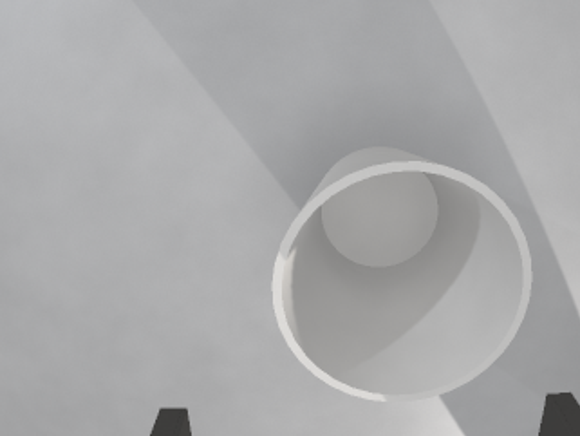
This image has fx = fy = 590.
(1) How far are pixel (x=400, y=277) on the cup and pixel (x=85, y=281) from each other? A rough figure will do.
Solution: roughly 0.16 m
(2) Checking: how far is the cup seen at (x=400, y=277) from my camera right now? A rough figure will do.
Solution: 0.26 m, roughly.
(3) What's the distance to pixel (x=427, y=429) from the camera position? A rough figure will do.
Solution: Somewhere near 0.31 m.
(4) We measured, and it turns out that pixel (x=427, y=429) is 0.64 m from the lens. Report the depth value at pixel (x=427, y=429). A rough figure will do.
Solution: Based on your figure, 0.64 m.
